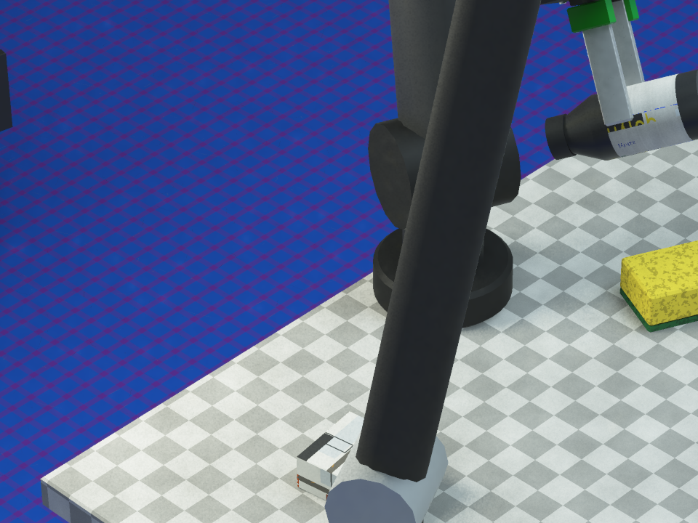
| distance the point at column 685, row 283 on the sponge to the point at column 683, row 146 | 0.25 m |
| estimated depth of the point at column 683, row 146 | 2.76 m |
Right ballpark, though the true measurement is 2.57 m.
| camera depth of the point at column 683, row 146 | 2.57 m |
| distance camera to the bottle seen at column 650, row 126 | 1.98 m |
